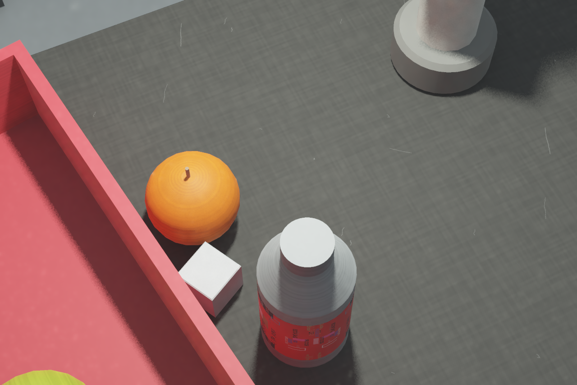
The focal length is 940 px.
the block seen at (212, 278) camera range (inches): 24
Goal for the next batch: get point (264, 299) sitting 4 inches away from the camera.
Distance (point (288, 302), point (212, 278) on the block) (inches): 4
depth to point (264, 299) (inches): 21
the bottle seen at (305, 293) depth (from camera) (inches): 21
